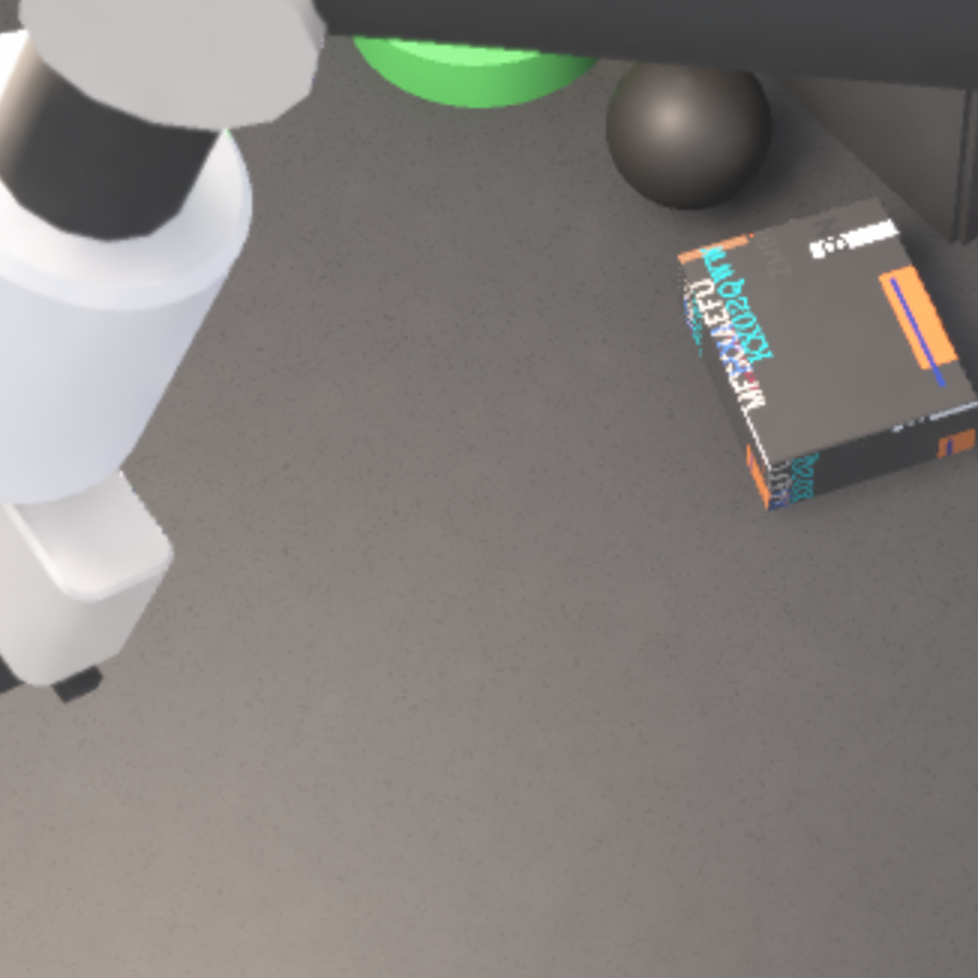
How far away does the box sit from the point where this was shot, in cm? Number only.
112.2
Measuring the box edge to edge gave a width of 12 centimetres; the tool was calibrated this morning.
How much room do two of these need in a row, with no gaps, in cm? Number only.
24
